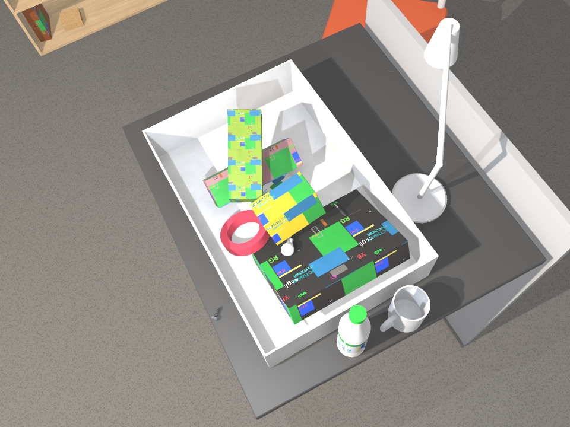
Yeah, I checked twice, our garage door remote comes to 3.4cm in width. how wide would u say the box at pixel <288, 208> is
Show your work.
Distance ≈ 109.9 cm
Endpoints: (263, 225), (314, 191)
Size in the image = √((314 − 263)² + (225 − 191)²) = 61 px
Focal length ≈ 550 px
True size = distance × size in the image / focal length = 109.9 × 61 / 550 = 12.2 cm
